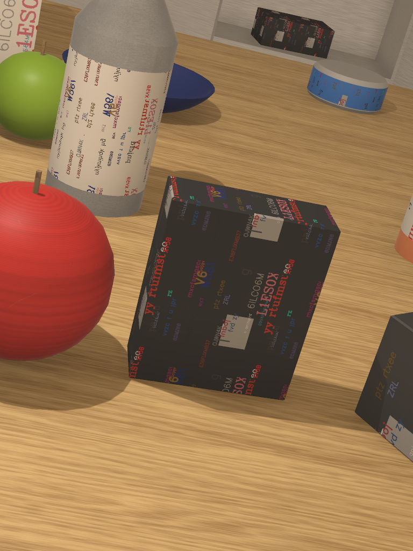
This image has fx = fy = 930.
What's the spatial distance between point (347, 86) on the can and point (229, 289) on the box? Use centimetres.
62 centimetres
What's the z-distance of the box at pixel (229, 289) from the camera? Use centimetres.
Its depth is about 41.4 centimetres.
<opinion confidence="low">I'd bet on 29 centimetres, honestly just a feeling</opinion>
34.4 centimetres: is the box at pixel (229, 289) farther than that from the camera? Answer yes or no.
yes
